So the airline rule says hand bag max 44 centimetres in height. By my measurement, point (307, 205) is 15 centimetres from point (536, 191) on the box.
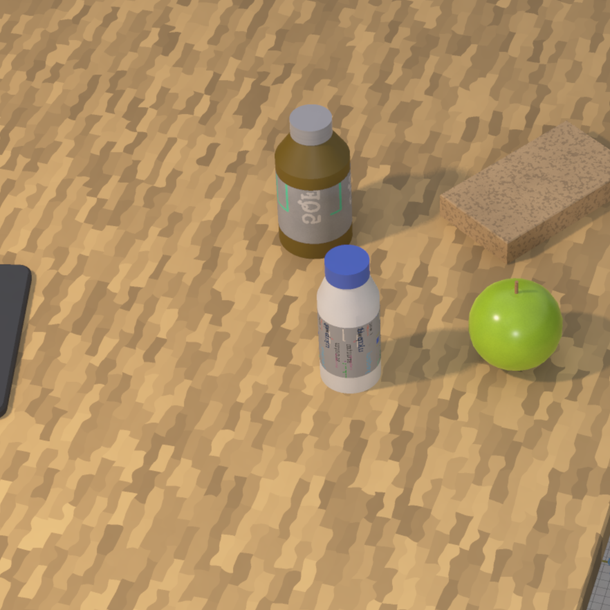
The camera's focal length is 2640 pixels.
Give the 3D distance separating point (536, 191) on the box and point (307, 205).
Straight-line distance, point (536, 191) on the box to point (307, 205): 15 centimetres.
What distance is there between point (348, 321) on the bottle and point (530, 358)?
A straight line from point (348, 321) on the bottle to point (530, 358) would be 11 centimetres long.
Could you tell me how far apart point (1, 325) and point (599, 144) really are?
As the crow flies, point (1, 325) to point (599, 144) is 40 centimetres.
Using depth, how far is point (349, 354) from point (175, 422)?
A string stretched from point (349, 354) to point (175, 422) would measure 11 centimetres.
